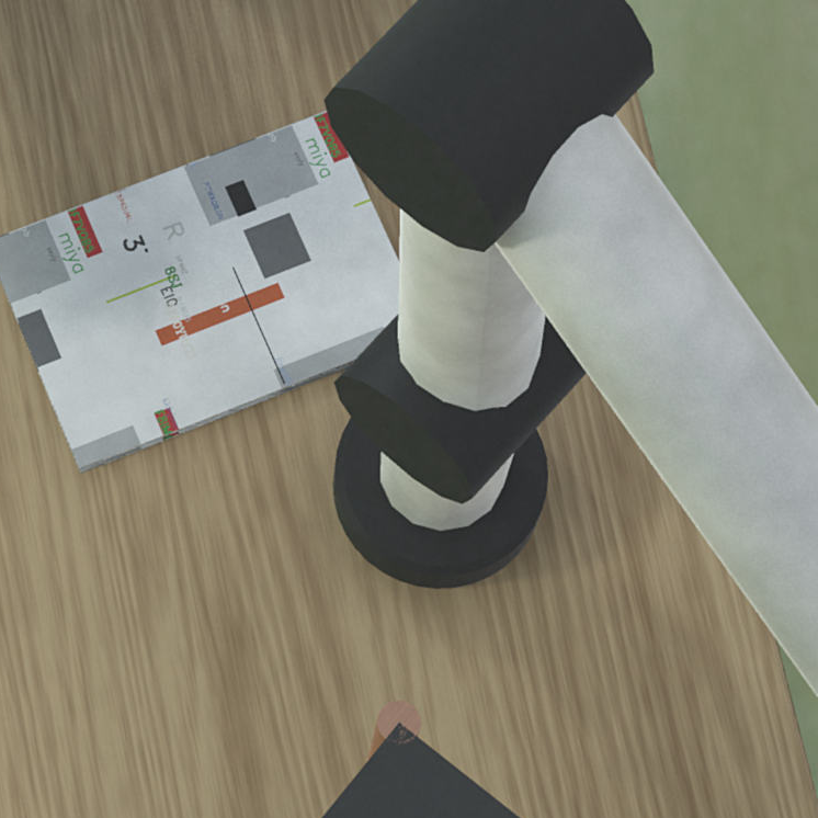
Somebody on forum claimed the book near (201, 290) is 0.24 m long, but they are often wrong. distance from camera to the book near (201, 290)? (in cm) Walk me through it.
Actual size ≈ 20.0 cm
Edge pixels: (33, 357), (379, 220)
Apparent size = √((379 − 33)² + (357 − 220)²) = 372 px
Focal length ≈ 3080 px
Distance from the camera = focal length × actual size / apparent size = 3080 × 20.0 / 372 = 165.6 cm
